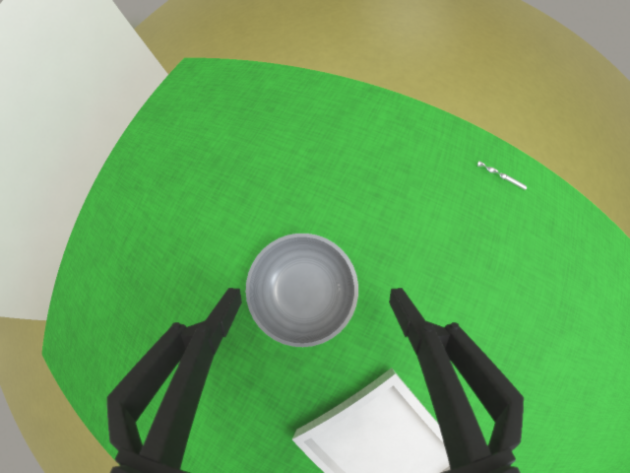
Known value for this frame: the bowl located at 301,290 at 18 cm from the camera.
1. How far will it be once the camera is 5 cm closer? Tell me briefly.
That would be 13 cm.
